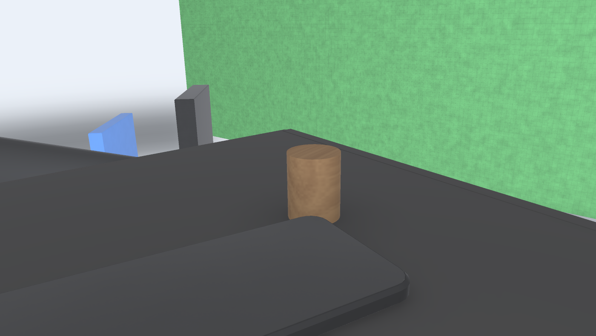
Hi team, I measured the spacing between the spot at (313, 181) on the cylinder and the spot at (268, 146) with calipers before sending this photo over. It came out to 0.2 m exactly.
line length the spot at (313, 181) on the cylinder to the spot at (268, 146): 0.2 m
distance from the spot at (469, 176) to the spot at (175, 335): 4.965 m
